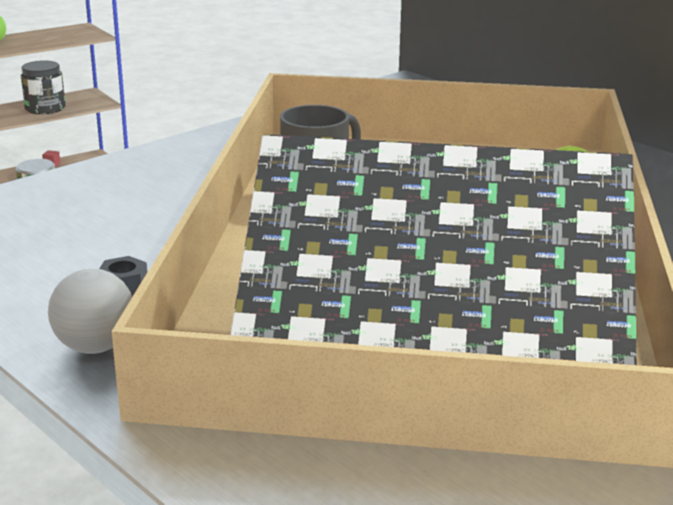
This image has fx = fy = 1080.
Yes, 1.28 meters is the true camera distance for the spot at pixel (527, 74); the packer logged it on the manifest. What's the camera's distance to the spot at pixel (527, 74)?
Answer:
1.28 meters from the camera.
